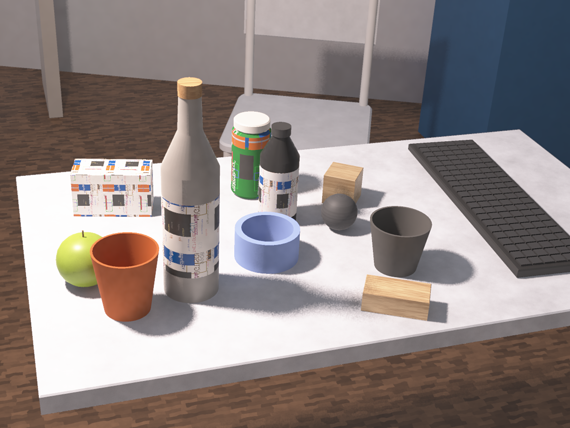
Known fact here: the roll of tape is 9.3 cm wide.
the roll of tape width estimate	9.3 cm
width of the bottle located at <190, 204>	7.5 cm
